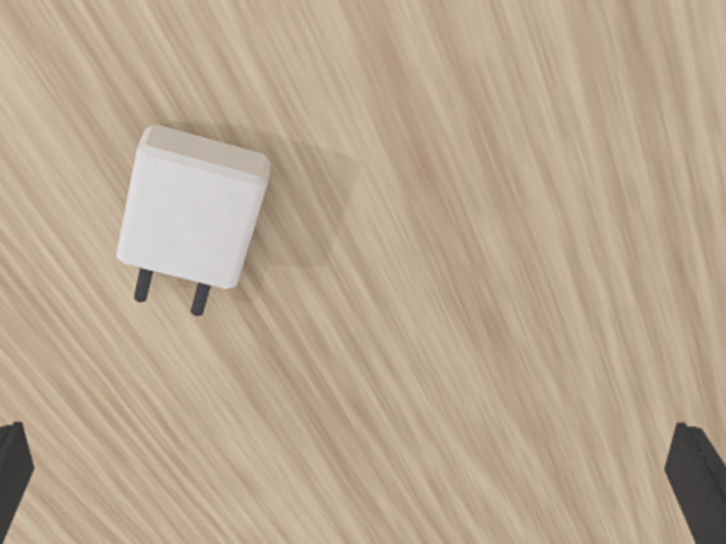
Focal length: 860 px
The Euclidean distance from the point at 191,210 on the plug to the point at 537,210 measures 10.9 cm.
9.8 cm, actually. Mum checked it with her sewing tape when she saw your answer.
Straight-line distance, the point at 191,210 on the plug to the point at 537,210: 9.8 cm.
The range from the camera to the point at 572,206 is 24.8 cm.
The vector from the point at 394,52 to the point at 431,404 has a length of 12.5 cm.
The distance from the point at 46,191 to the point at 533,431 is 17.8 cm.
